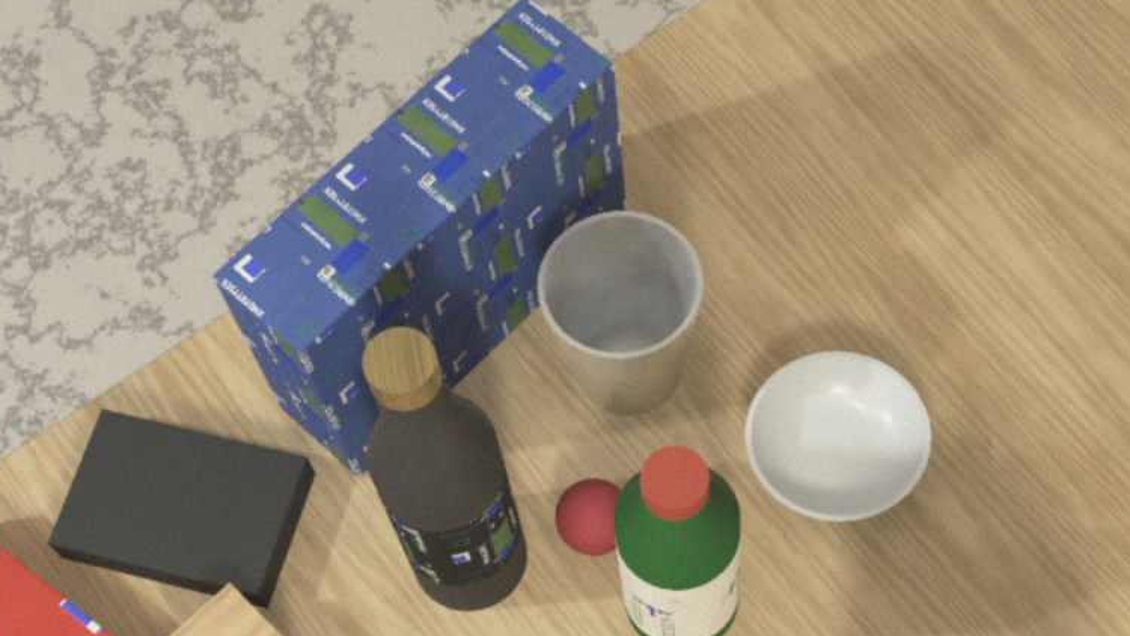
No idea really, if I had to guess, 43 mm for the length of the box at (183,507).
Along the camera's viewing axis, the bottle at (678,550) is 840 mm out.
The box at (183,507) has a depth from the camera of 968 mm.
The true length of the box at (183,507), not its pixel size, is 119 mm.
